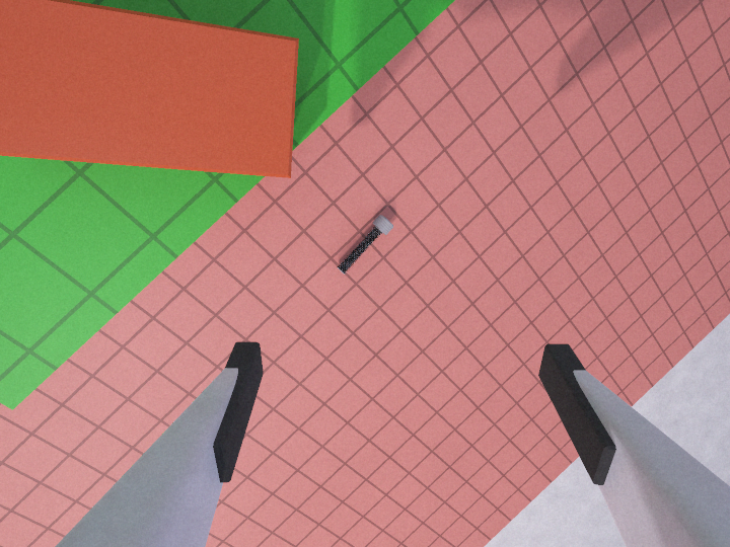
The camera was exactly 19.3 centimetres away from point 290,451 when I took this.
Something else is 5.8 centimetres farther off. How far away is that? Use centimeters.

25.1 centimetres

